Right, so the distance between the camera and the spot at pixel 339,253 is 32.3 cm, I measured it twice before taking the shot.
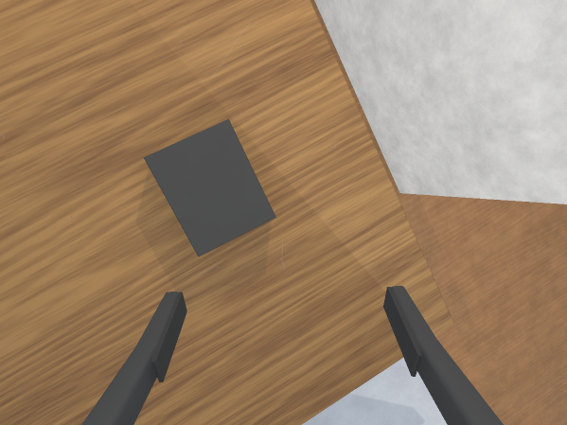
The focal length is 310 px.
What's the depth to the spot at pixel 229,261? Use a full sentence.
Along the camera's viewing axis, the spot at pixel 229,261 is 30 cm out.

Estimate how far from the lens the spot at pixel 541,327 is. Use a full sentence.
In camera coordinates, the spot at pixel 541,327 has a depth of 110 cm.

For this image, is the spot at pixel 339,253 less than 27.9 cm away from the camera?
No.

